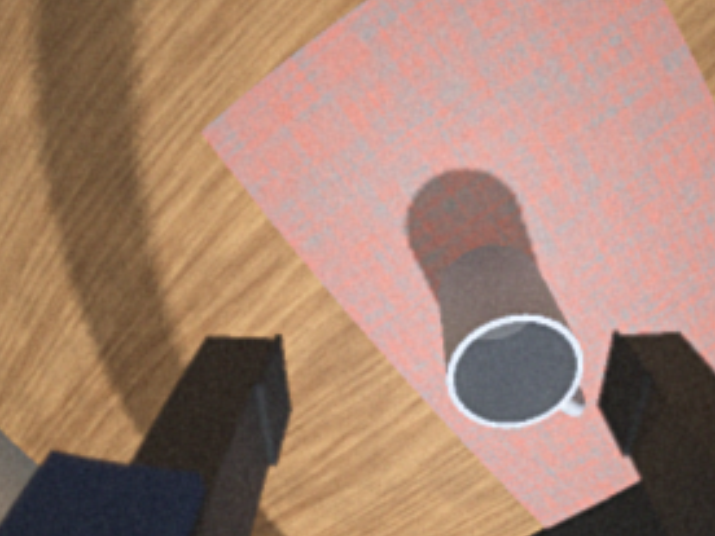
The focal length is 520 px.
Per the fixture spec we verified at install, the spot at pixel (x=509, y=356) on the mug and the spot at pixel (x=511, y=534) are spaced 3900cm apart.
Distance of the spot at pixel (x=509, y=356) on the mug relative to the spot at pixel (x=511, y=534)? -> I think there's been a mix-up: it looks like 22.8cm, not 3900cm.
